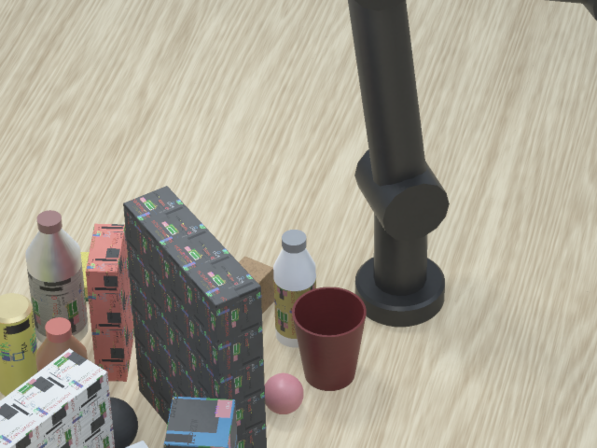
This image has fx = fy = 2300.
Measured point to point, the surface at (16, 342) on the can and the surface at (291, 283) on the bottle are 34 centimetres apart.
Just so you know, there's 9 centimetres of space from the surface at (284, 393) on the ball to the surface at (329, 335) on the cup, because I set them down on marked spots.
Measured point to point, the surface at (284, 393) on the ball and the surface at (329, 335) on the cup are 9 centimetres apart.
